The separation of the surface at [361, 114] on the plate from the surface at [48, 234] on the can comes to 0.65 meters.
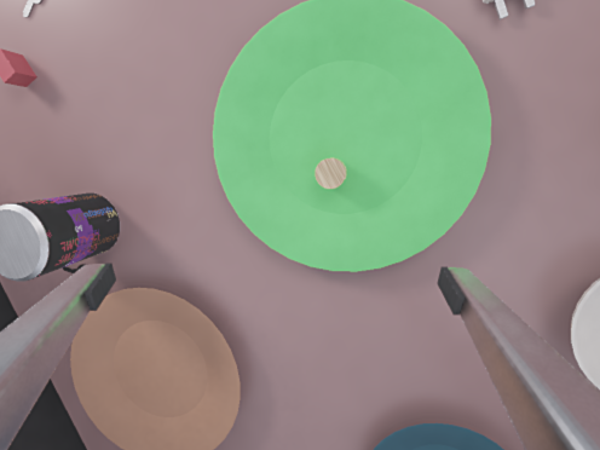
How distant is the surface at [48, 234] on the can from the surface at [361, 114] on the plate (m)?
0.65 meters
